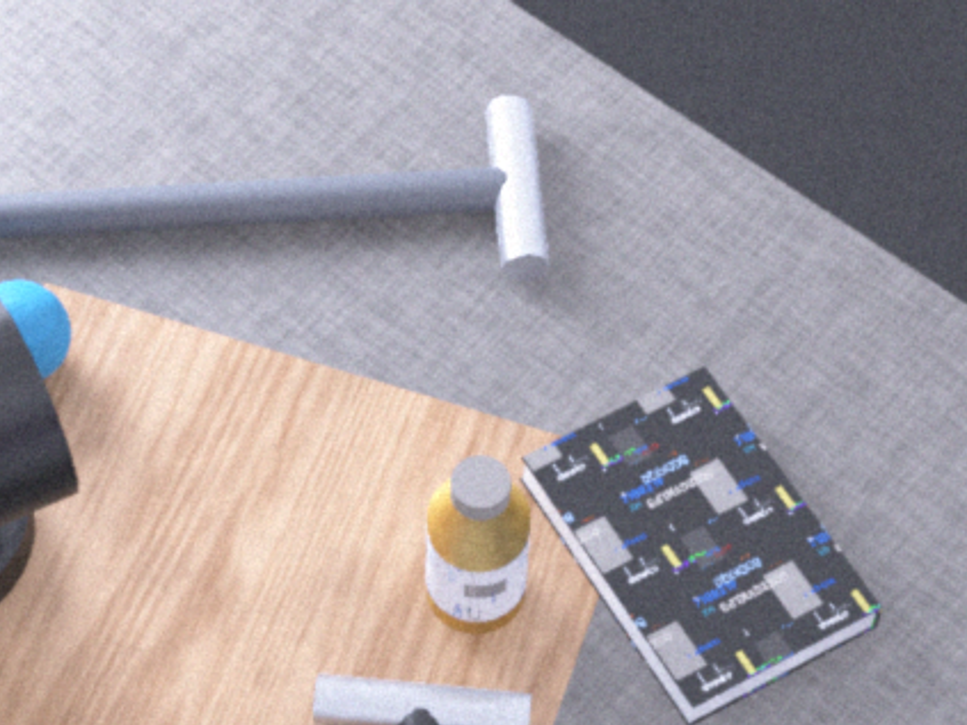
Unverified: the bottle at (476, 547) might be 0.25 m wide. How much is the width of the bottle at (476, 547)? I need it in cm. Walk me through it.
Depth ~ 145.0 cm
Edge pixels: (429, 542), (527, 546)
Size in pixels = sqrt((527 - 429)**2 + (546 - 542)**2) = 98 px
Focal length ~ 2880 px
Real size = depth * size in pixels / focal length = 145.0 * 98 / 2880 = 4.9 cm
